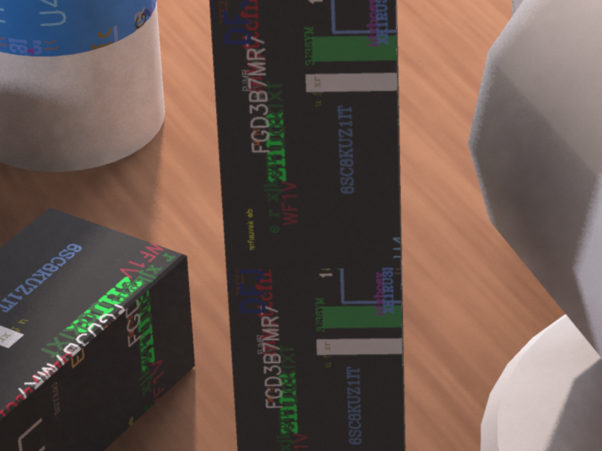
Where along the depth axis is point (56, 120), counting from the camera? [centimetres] Around 81.3 cm
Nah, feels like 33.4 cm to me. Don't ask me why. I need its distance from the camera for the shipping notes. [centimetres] Around 81.3 cm
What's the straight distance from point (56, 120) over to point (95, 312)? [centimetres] Around 12.5 cm
